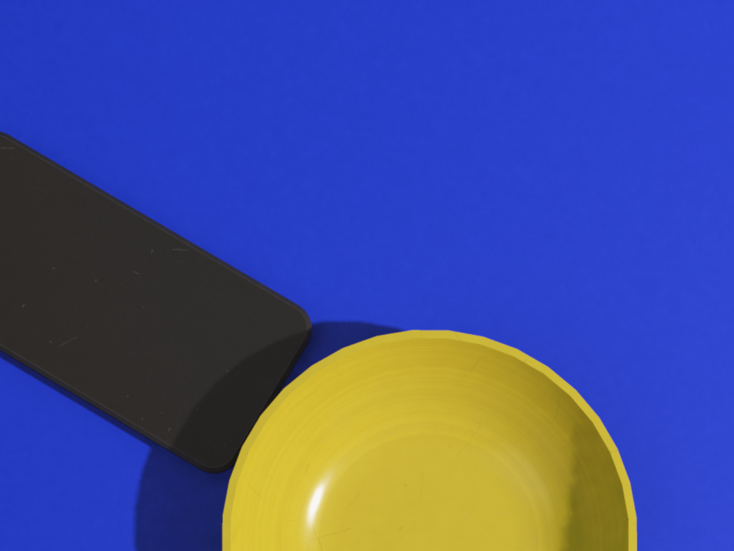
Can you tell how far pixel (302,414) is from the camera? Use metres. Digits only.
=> 1.33
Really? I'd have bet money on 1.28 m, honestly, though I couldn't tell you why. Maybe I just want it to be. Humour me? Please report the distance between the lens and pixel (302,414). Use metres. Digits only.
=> 1.33
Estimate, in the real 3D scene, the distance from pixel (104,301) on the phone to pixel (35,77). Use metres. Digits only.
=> 0.09
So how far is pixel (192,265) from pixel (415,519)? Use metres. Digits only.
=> 0.13
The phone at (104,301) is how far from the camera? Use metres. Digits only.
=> 1.35
